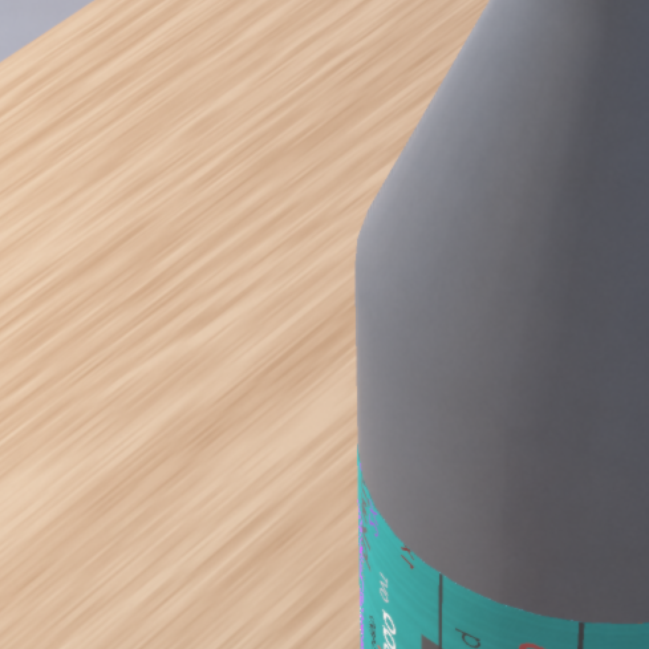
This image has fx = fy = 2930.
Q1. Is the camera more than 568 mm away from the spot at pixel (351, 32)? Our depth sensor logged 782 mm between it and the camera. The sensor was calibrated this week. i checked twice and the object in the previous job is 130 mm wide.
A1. yep

